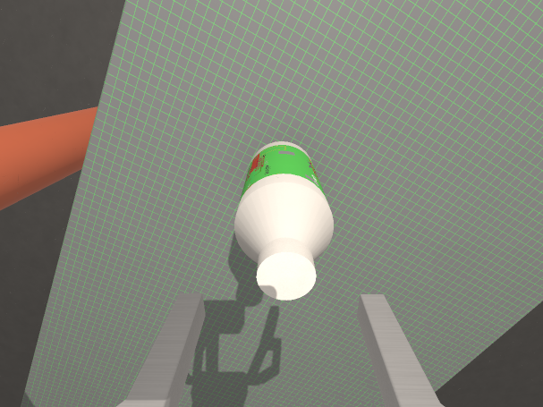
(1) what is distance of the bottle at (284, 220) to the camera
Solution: 16.5 cm.
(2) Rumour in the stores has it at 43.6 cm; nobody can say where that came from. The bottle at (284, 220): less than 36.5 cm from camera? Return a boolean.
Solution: True
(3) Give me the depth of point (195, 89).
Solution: 26.7 cm.
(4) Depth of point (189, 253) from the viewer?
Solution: 33.9 cm.
